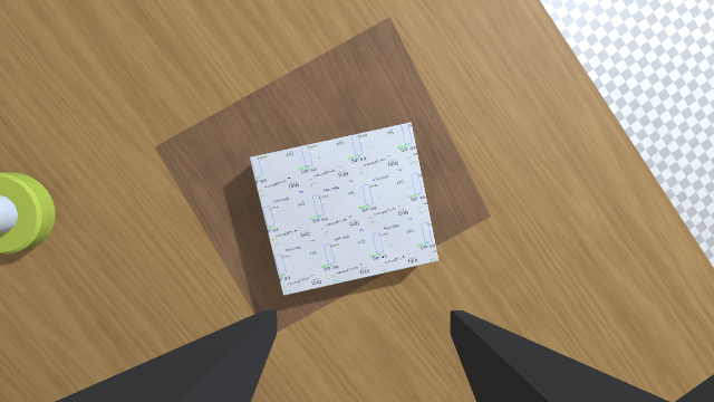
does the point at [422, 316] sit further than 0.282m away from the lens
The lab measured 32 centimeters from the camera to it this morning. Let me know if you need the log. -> Yes.
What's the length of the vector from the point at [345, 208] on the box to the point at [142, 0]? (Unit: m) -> 0.234m.
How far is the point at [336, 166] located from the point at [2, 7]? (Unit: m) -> 0.295m.
